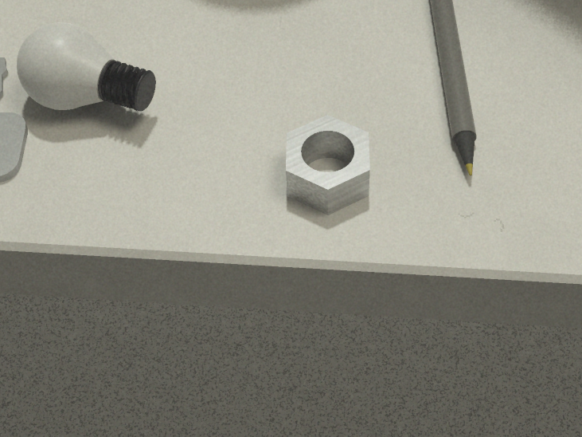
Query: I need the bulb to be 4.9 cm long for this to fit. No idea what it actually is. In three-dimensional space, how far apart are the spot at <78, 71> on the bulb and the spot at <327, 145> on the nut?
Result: Roughly 8.2 cm in a straight line.
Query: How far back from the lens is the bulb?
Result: That's 33 cm.
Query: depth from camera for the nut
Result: 33.2 cm.
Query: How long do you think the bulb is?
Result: 3.9 cm end to end.
